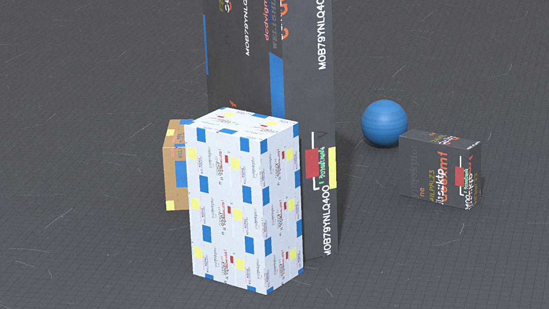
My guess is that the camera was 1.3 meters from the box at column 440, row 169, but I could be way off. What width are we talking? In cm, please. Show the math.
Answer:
Distance from the camera ≈ 164.4 cm
Opposite edges: (399, 161), (480, 177)
Apparent size = √((480 - 399)² + (177 - 161)²) = 83 px
Focal length ≈ 1510 px
Real size = distance from the camera · apparent size / focal length = 164.4 · 83 / 1510 = 9.0 cm
